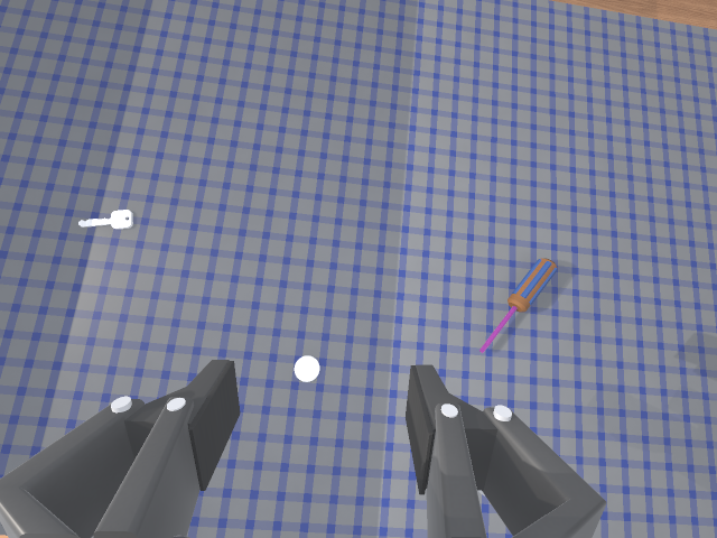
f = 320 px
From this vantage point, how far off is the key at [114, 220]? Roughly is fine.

Around 33 cm.

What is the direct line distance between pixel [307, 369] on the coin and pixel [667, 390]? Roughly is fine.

Around 40 cm.

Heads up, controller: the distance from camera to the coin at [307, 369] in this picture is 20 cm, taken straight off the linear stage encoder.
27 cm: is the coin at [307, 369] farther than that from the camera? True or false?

False.

